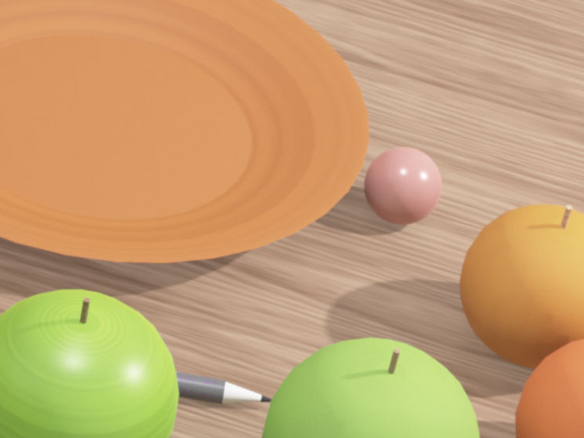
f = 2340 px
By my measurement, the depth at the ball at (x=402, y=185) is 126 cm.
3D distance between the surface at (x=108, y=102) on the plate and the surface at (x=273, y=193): 11.8 cm.
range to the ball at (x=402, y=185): 126 cm.
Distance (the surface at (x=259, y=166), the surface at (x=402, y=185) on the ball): 8.6 cm.
